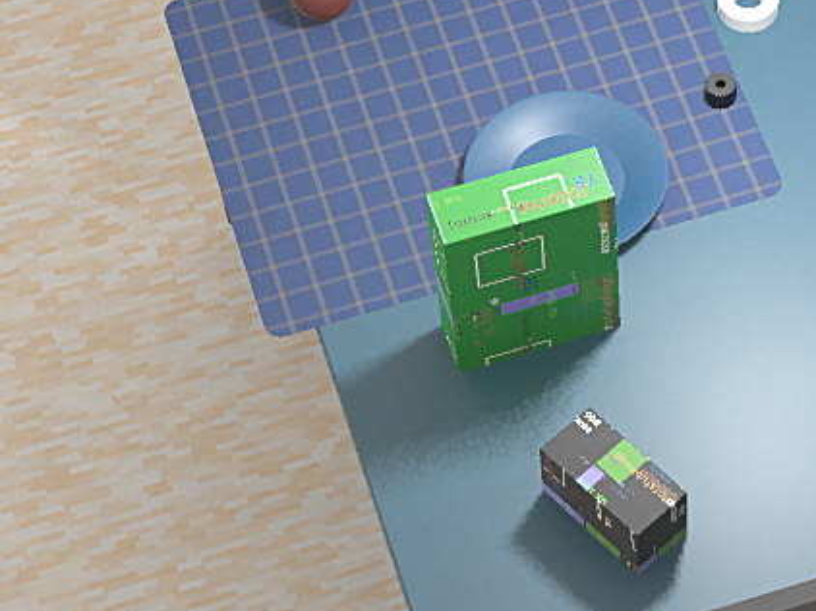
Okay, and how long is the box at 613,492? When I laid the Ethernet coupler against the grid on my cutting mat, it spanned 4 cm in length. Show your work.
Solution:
Depth ≈ 291.4 cm
Edge pixels: (555, 438), (673, 544)
Size in the image = √((673 − 555)² + (544 − 438)²) = 159 px
Focal length ≈ 3200 px
Actual size = depth × size in the image ÷ focal length = 291.4 × 159 ÷ 3200 = 14.5 cm
